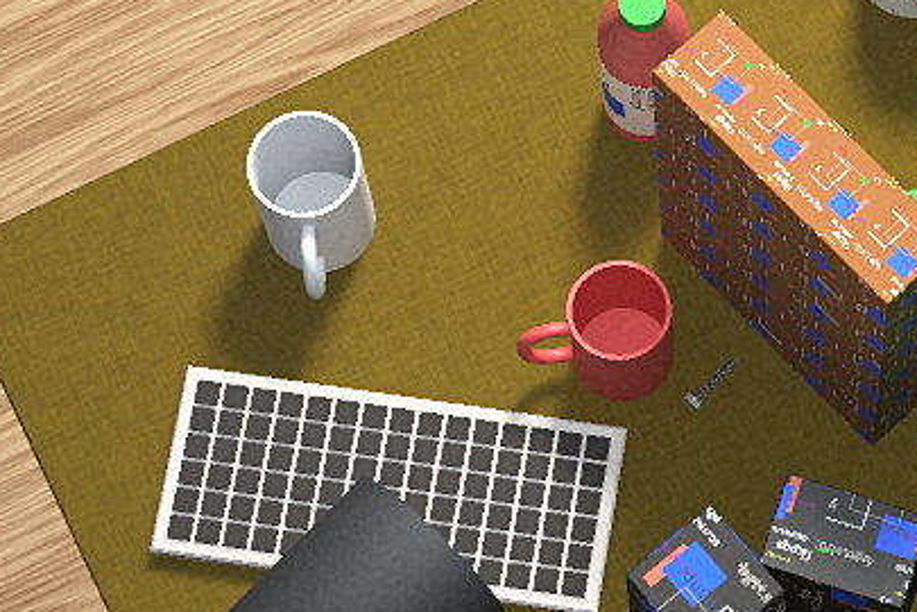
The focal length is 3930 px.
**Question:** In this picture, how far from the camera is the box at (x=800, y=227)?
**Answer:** 2.4 m.

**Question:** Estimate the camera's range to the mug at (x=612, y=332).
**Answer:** 2.68 m.

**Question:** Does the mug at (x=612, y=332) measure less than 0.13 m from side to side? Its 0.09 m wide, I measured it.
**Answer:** Yes.

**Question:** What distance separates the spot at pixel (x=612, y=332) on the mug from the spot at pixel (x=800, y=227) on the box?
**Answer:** 0.32 m.

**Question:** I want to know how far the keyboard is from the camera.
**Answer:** 2.69 m.

